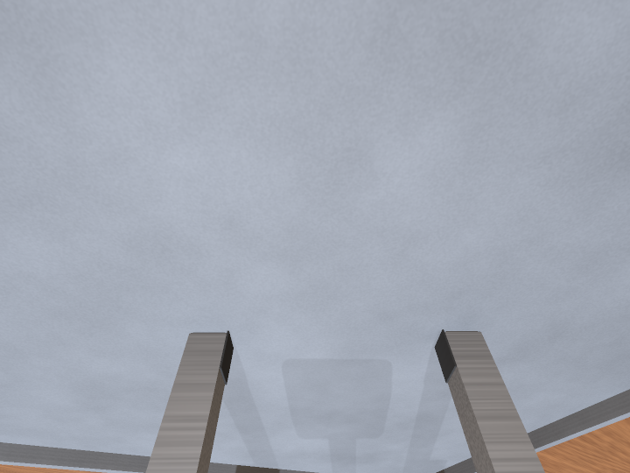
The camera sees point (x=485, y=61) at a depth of 0.064 m.
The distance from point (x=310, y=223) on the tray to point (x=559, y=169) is 0.062 m.
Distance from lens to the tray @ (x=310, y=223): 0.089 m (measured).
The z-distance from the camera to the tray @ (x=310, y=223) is 0.089 m.
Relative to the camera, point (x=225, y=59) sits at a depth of 0.062 m.
